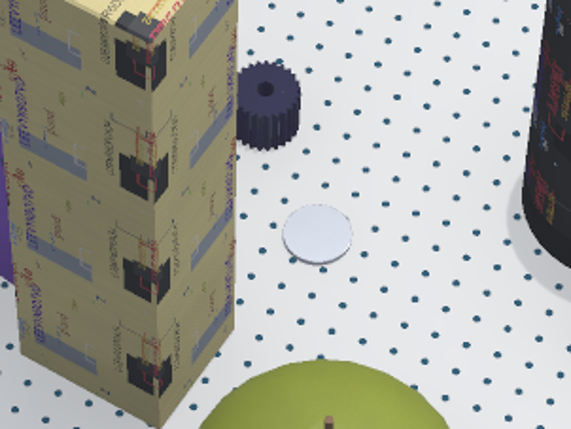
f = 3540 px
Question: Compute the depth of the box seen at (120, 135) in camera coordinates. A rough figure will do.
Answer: 91 cm

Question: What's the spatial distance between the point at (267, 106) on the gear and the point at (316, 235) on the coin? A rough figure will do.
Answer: 4 cm

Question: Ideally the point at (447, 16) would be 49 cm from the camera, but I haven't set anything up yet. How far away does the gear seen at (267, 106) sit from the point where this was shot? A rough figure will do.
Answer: 107 cm

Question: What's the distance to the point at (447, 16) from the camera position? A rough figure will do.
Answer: 111 cm

